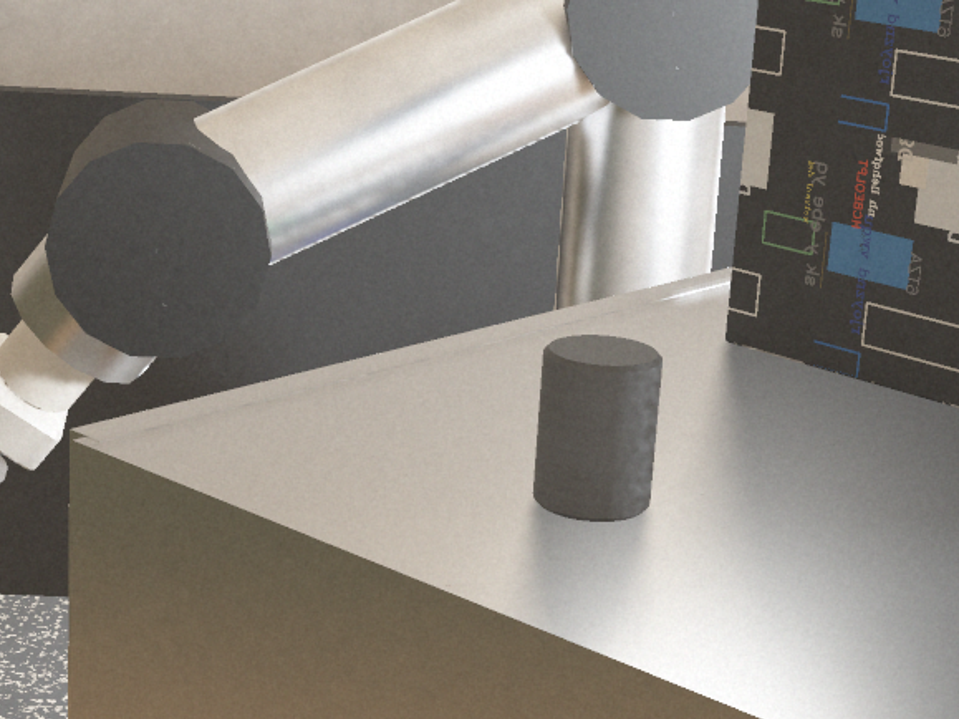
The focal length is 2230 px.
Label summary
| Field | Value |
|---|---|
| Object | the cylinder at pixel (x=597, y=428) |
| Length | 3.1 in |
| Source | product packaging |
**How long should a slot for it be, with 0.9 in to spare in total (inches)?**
That would be 4 in.

